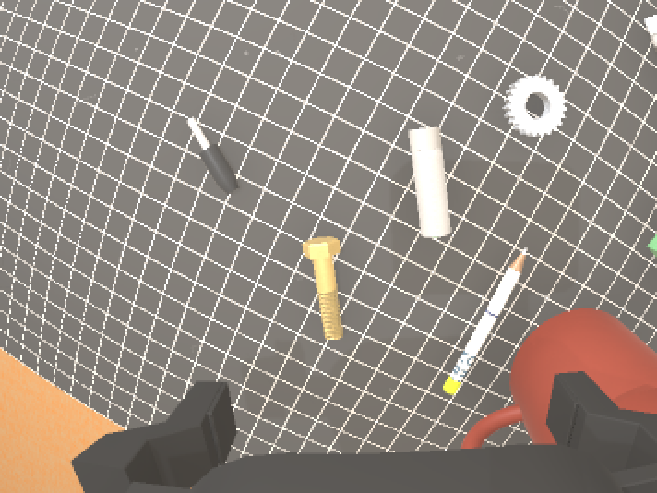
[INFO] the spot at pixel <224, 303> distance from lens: 242 mm.
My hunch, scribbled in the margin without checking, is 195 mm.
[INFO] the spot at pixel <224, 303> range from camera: 242 mm.
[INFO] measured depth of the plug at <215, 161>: 214 mm.
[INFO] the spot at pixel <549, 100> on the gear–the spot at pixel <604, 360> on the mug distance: 121 mm.
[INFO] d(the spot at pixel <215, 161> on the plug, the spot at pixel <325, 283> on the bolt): 79 mm.
